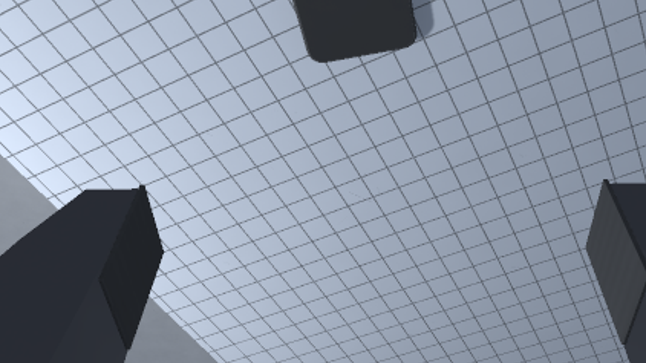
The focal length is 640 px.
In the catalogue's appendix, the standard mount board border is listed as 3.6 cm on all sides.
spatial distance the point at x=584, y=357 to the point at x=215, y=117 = 41.9 cm.
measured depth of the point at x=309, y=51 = 40 cm.
